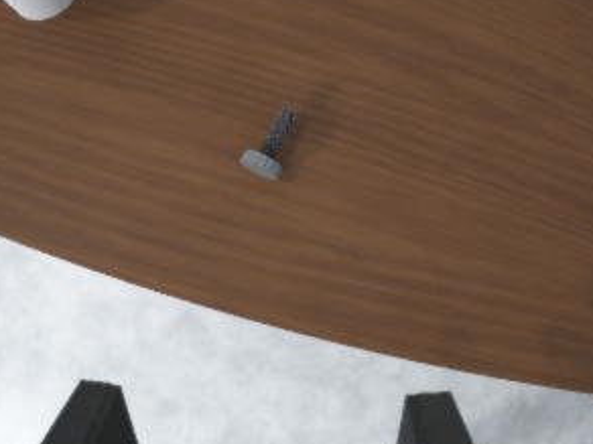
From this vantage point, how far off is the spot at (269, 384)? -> Somewhere near 1.042 meters.
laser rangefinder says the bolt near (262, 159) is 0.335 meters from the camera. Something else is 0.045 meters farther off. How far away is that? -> That comes to 0.38 meters.
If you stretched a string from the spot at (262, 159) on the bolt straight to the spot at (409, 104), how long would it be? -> Straight line: 0.133 meters.
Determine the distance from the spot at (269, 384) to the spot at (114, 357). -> I get 0.338 meters.
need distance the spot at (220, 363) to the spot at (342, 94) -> I get 0.797 meters.
